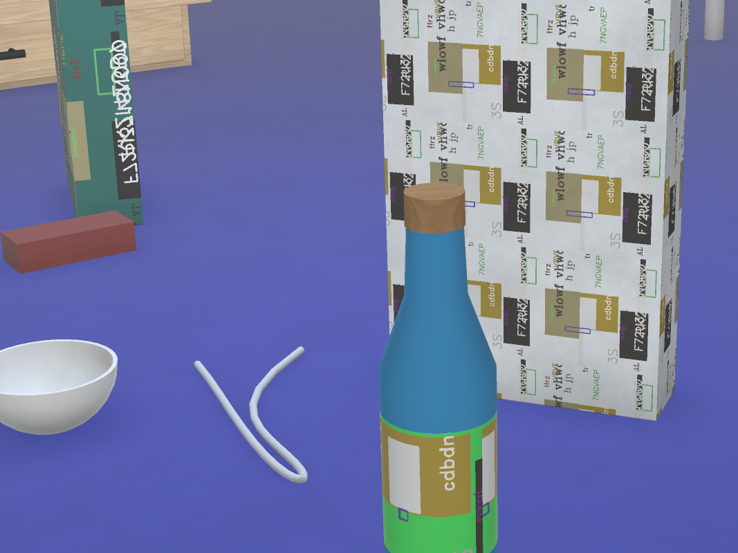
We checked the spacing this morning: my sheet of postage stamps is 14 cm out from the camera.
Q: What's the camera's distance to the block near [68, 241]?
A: roughly 136.9 cm
